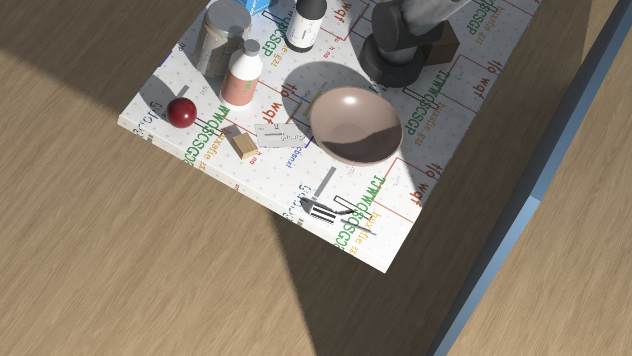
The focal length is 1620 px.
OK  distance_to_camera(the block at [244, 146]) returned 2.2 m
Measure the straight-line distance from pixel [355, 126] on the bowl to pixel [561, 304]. About 0.76 m
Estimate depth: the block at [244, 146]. 2.2 m
